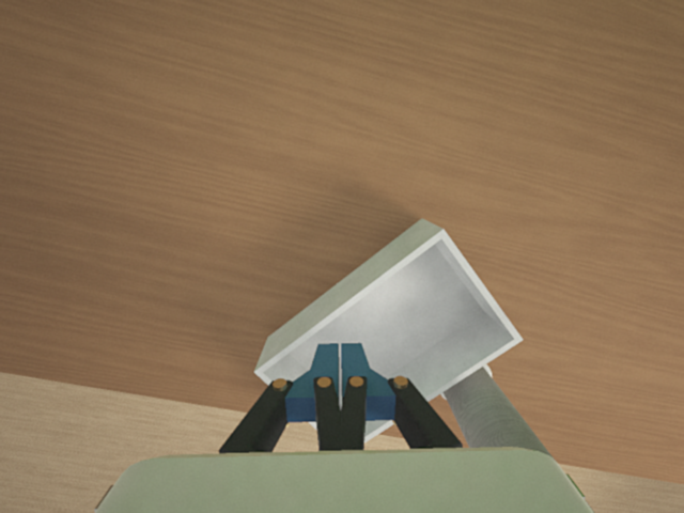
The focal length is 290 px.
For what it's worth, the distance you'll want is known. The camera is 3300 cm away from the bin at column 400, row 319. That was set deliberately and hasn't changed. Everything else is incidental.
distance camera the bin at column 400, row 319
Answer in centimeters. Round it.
I think there's been a mix-up: it looks like 46 cm, not 3300 cm.

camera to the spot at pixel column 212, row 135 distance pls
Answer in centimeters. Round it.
38 cm

